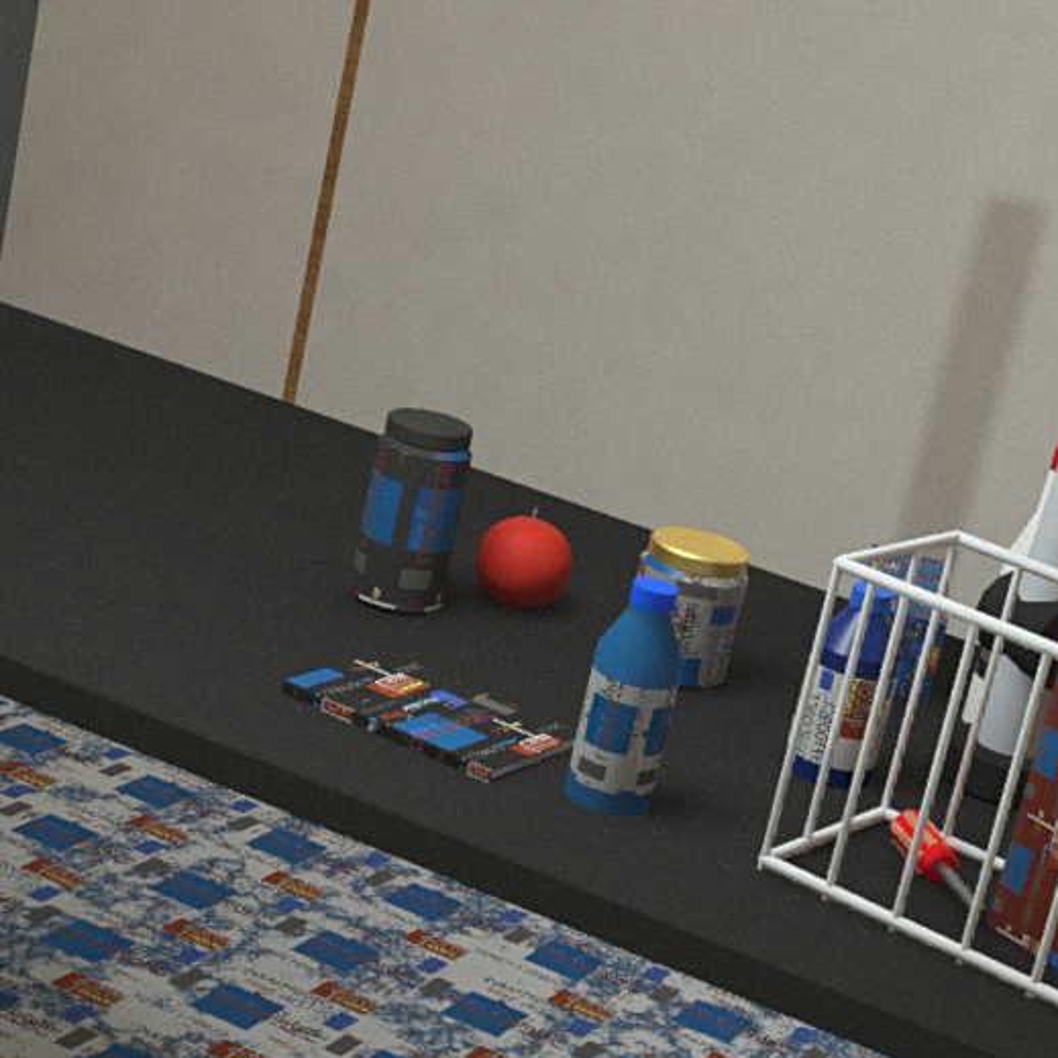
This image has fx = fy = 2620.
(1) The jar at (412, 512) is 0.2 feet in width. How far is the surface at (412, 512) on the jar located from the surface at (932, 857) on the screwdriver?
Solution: Straight line: 1.5 feet.
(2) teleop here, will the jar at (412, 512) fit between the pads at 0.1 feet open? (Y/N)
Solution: N
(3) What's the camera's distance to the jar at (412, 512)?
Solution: That's 5.7 feet.
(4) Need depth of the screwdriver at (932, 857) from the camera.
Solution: That's 5 feet.
